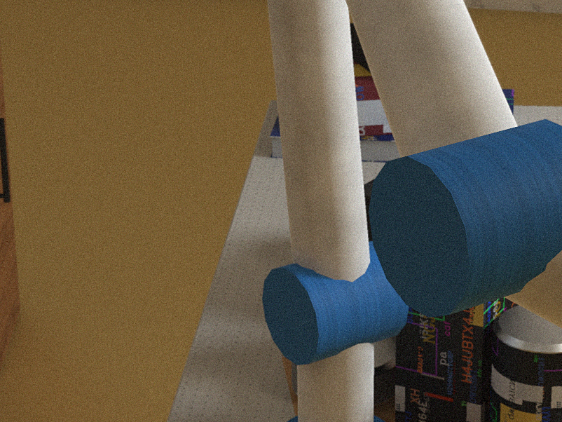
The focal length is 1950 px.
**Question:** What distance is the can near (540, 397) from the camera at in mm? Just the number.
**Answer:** 1355

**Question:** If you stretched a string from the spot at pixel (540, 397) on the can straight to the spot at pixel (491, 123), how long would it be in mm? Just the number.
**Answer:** 553

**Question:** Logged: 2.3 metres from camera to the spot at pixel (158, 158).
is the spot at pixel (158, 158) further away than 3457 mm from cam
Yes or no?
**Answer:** No.

